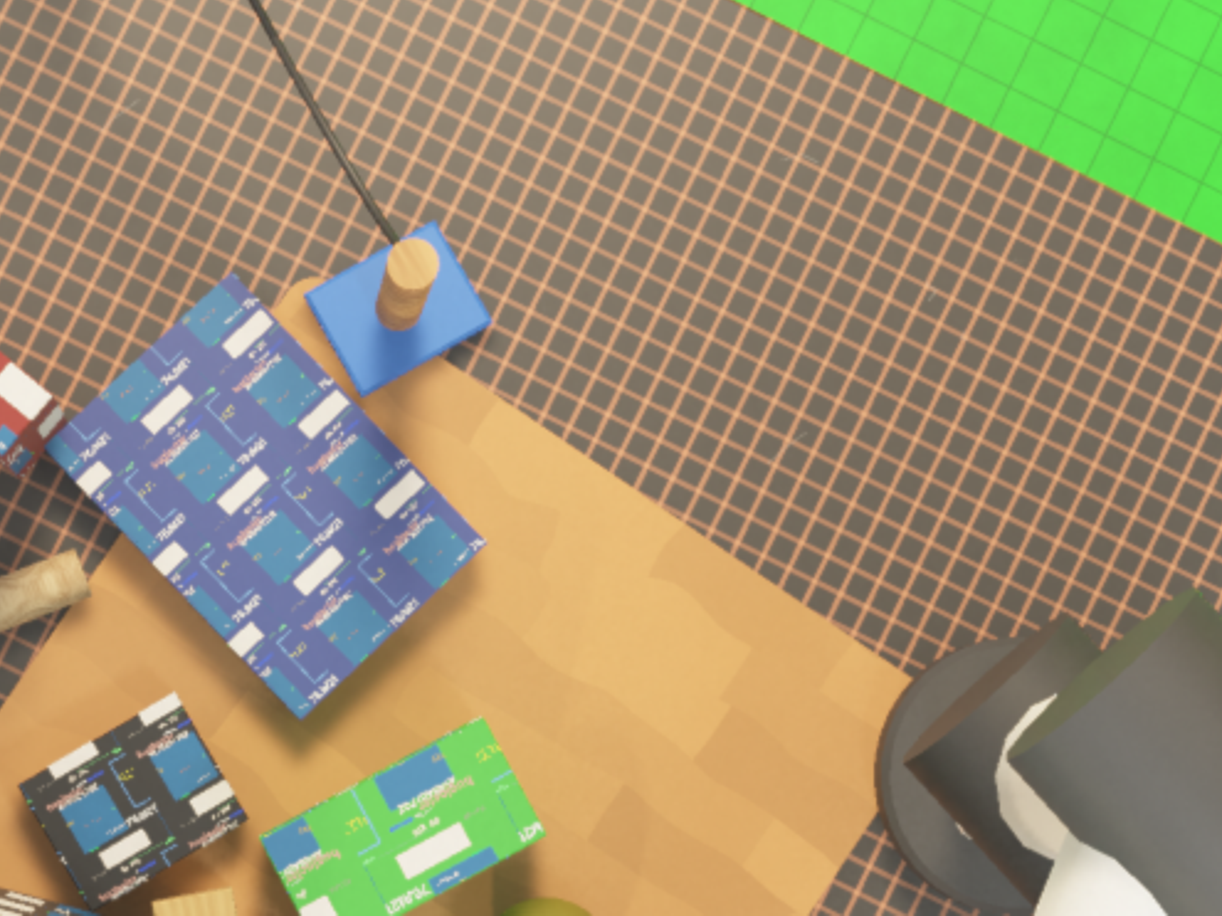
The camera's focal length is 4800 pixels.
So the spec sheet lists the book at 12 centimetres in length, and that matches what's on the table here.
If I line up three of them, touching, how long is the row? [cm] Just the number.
36

